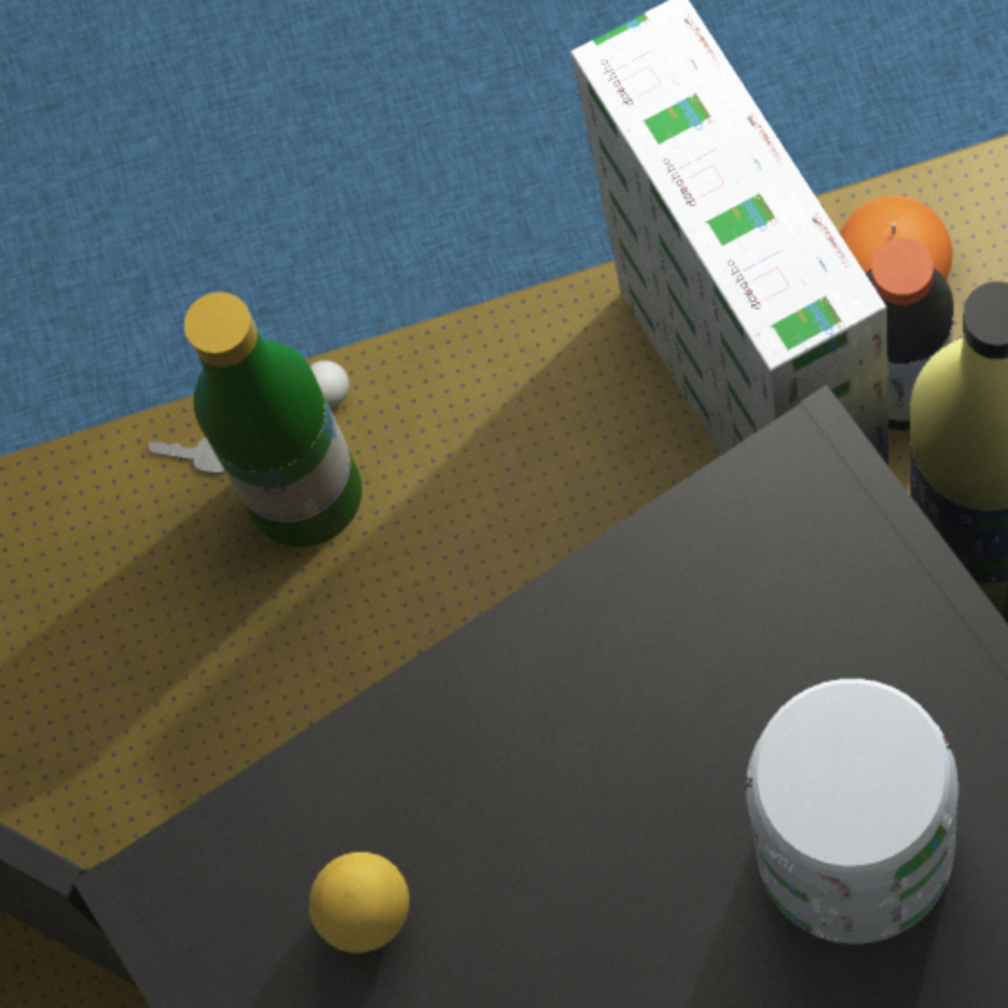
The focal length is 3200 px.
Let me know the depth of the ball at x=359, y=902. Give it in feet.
Roughly 4.2ft.
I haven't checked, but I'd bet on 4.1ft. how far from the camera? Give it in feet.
Roughly 4.2ft.
